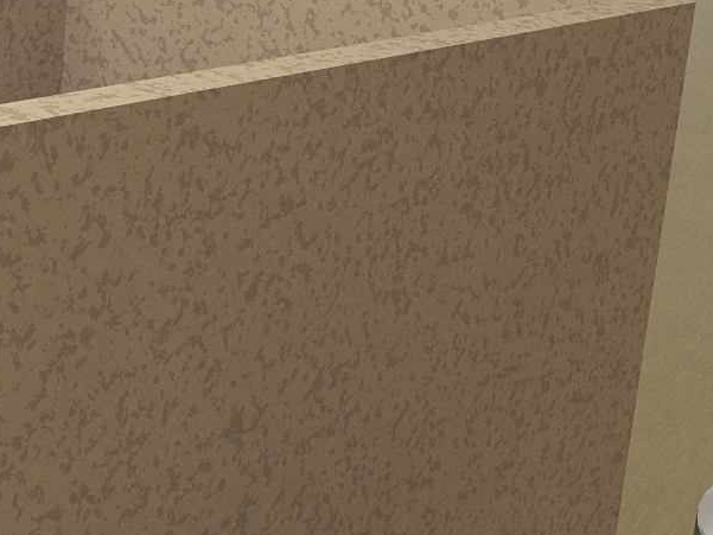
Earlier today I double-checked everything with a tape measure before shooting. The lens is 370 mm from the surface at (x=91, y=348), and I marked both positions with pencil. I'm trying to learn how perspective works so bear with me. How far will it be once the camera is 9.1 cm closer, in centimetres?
It works out to 27.9 cm.

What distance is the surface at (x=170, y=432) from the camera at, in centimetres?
Depth: 39.3 cm.

